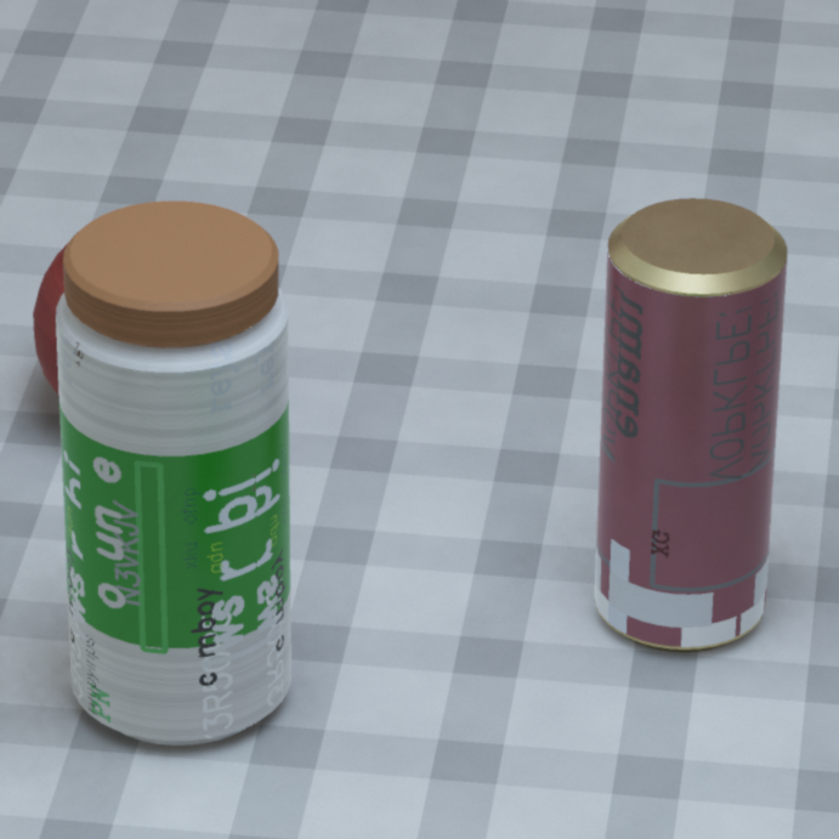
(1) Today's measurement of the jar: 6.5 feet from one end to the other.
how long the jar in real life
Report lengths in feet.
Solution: That 6.5 feet doesn't fit this picture. I'd estimate 0.5 feet.
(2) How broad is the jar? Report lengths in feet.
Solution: Around 0.2 feet.
